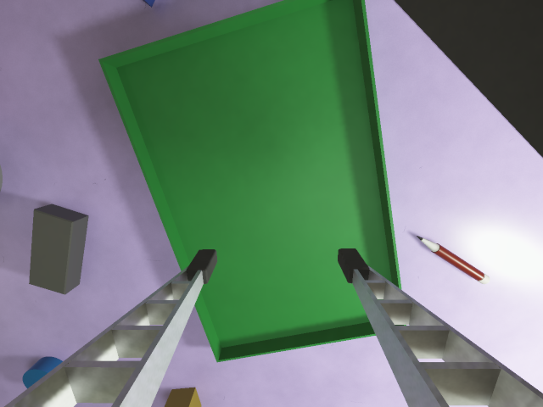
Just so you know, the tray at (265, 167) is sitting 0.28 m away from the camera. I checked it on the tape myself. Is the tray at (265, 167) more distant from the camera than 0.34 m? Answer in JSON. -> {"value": false}
